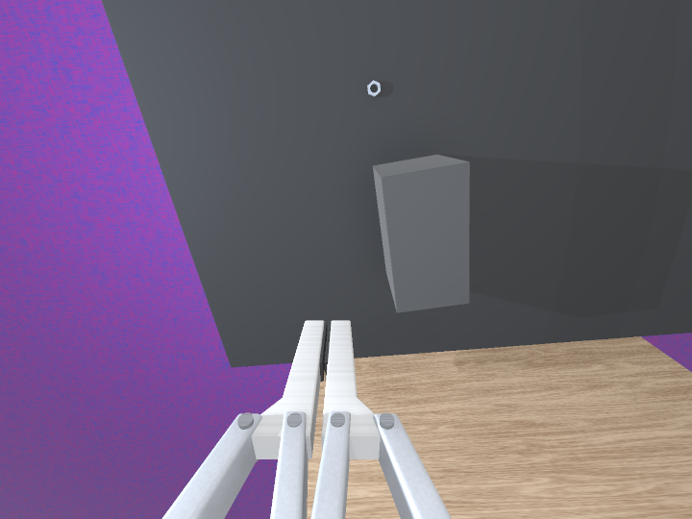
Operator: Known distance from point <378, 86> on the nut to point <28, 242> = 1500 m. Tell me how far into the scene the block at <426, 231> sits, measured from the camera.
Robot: 199 millimeters
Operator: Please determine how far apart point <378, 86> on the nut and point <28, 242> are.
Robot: 1500 m can't be right. It looks like about 1522 millimeters.
